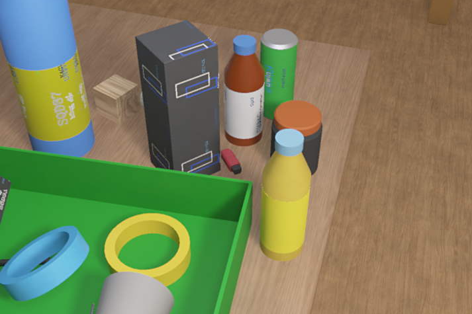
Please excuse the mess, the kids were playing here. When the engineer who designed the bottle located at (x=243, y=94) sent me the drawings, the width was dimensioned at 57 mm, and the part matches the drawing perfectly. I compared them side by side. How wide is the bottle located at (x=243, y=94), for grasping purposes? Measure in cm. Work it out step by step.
True size ≈ 5.7 cm (from the question)
Answer: 5.7 cm
